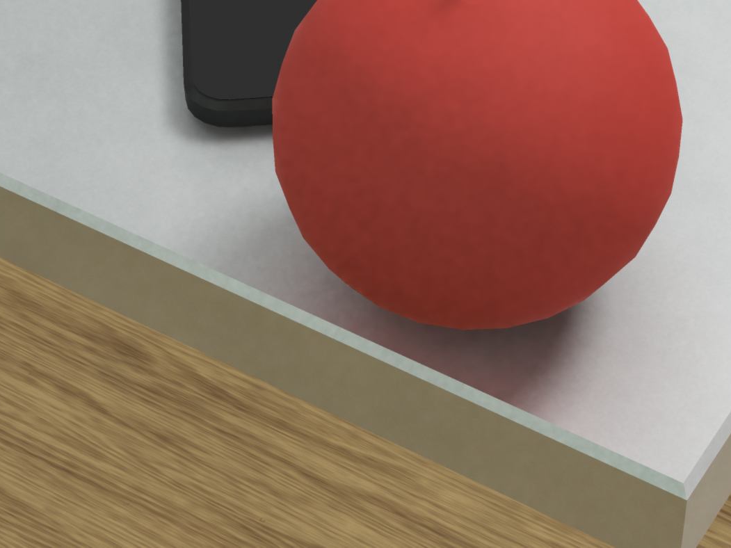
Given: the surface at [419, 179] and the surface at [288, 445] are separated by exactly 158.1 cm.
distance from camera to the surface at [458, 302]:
59.1 cm
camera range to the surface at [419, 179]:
57 cm
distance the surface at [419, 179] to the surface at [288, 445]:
158.1 cm
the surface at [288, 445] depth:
213.9 cm
